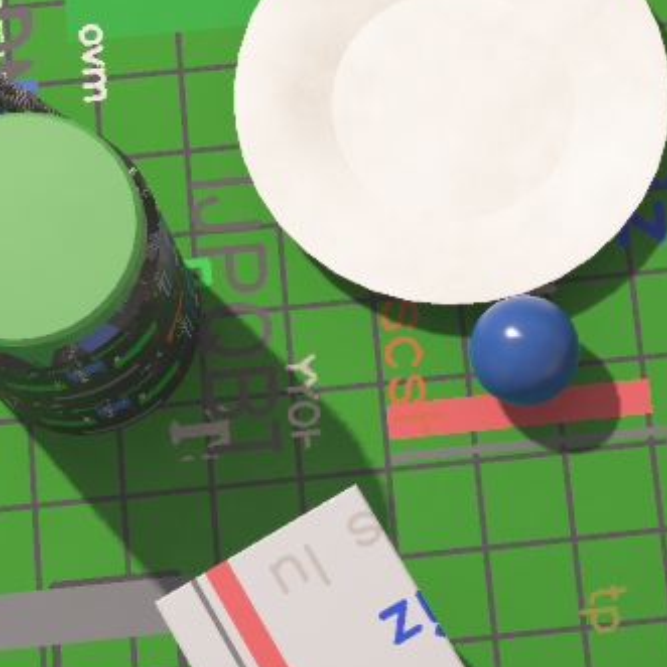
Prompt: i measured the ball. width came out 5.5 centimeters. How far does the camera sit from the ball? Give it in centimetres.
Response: 118.9 centimeters.

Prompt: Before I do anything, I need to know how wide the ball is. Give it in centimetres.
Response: 5.5 centimeters.

